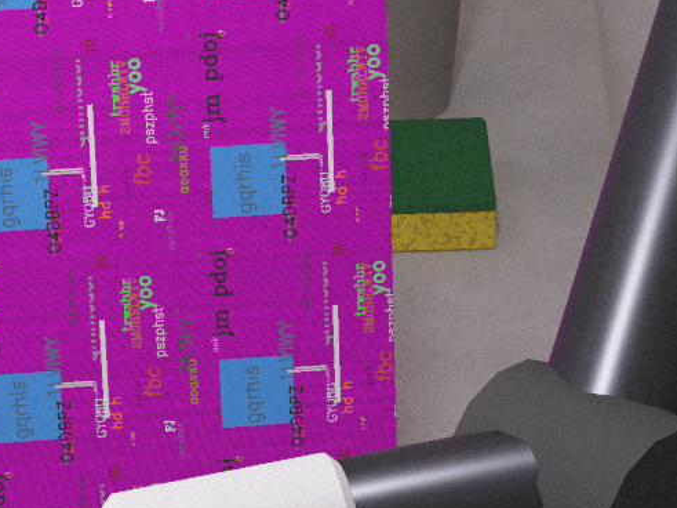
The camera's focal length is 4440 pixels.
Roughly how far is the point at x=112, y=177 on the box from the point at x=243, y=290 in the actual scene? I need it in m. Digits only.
0.07
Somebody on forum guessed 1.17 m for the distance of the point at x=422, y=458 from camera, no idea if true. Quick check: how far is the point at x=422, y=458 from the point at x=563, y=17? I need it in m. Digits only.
1.11
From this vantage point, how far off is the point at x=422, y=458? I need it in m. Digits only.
1.23
